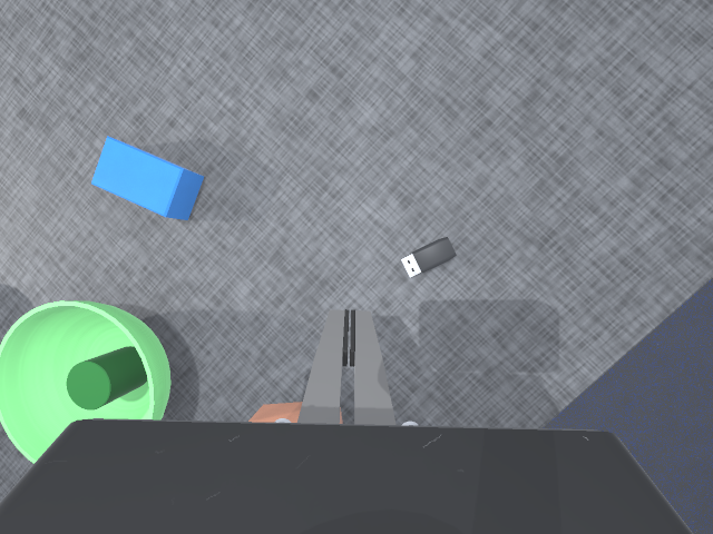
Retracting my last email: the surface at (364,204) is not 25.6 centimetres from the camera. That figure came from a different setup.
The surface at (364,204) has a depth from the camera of 24.7 centimetres.
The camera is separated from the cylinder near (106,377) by 23.2 centimetres.
